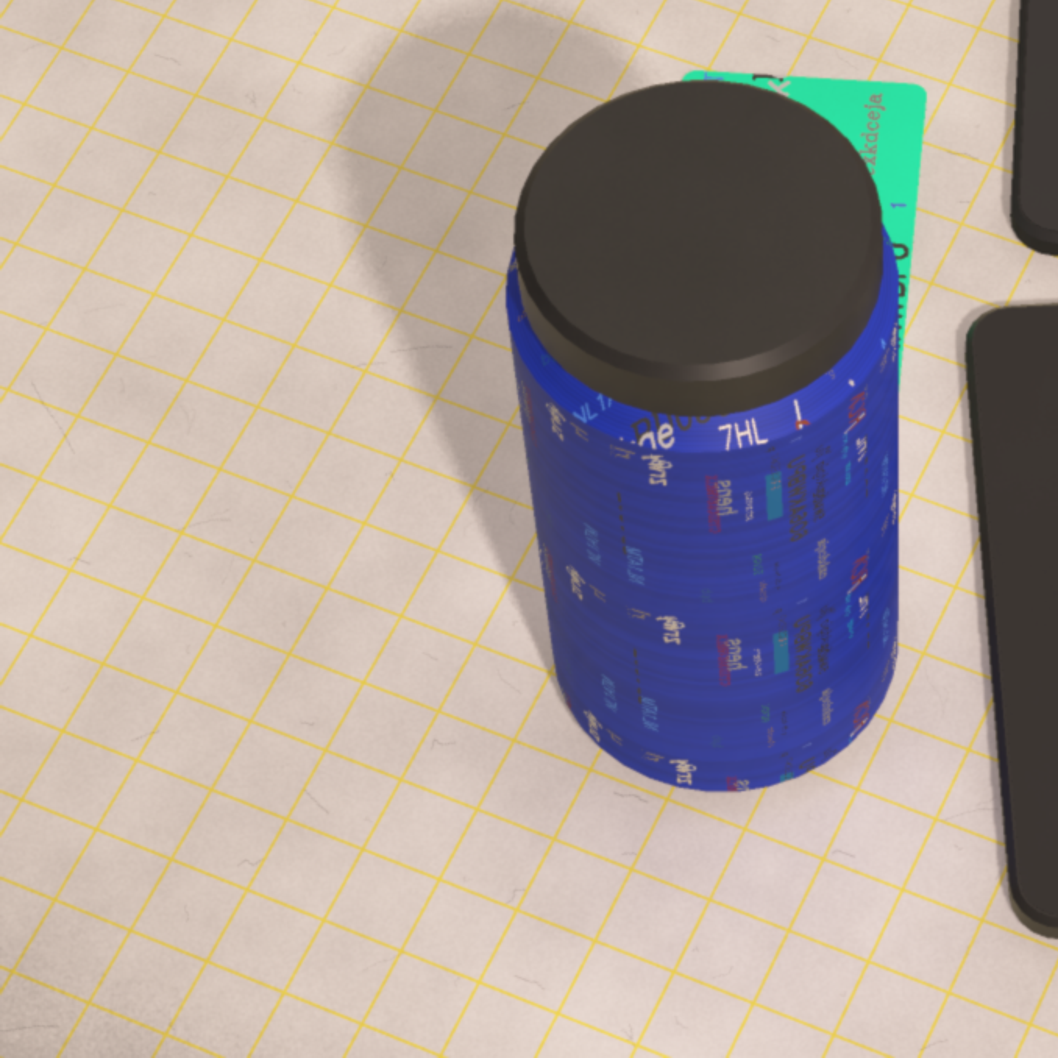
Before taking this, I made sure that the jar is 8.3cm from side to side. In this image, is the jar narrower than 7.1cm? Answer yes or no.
No
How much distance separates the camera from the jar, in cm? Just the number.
90.9
